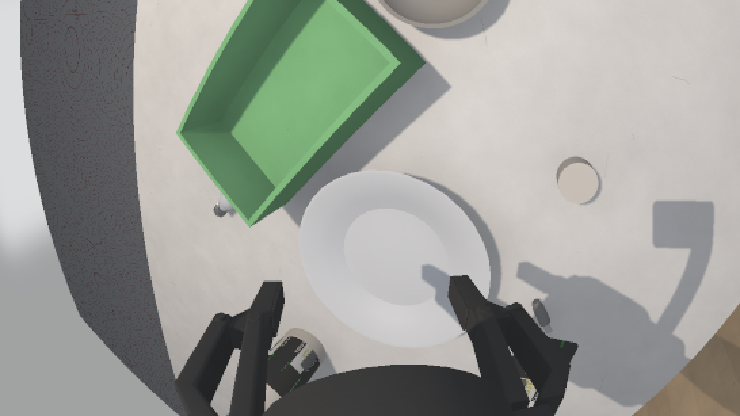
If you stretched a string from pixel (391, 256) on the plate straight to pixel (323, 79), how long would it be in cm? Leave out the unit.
15.2
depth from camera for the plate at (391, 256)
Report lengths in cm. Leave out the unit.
29.5
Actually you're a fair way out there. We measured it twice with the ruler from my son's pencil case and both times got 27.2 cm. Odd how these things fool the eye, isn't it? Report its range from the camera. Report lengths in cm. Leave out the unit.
27.2
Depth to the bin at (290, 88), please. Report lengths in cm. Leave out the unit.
25.2
